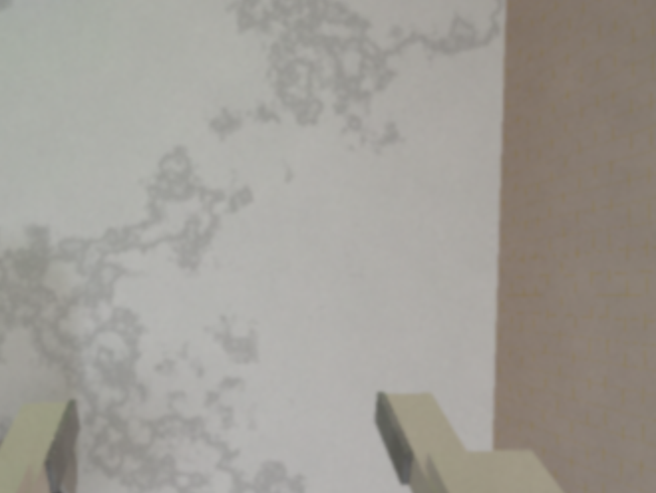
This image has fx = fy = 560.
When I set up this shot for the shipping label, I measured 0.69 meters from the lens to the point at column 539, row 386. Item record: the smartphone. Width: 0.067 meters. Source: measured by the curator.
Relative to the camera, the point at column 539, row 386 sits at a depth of 0.69 meters.
